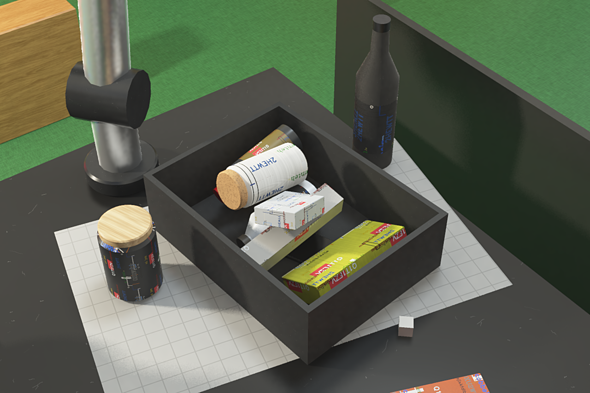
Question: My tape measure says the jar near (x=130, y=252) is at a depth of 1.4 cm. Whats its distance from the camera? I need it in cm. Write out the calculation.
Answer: 1.4 cm can't be right, so I'll go by the picture.
True size ≈ 15.4 cm
Opposite edges: (122, 205), (137, 300)
Size in the image = √((137 - 122)² + (300 - 205)²) = 96 px
Focal length ≈ 890 px
Depth = focal length × true size / size in the image = 890 × 15.4 / 96 = 142.8 cm
